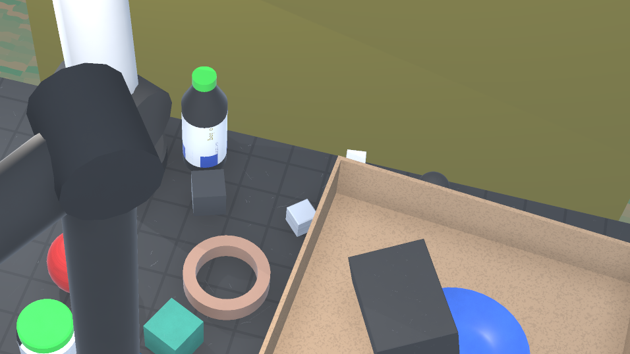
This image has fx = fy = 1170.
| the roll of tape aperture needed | 0.1 m |
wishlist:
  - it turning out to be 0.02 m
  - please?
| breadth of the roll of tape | 0.1 m |
